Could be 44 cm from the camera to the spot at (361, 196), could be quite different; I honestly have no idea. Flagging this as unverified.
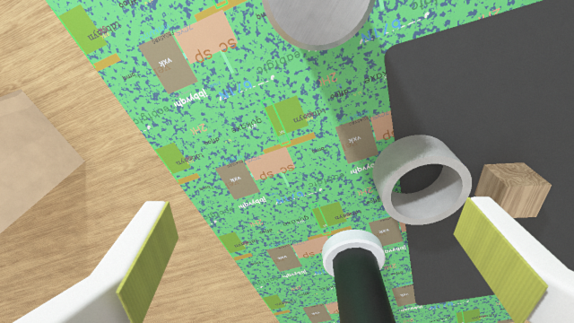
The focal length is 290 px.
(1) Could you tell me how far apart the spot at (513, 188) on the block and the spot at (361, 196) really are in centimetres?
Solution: 16.4
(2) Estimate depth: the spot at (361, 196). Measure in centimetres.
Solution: 38.8
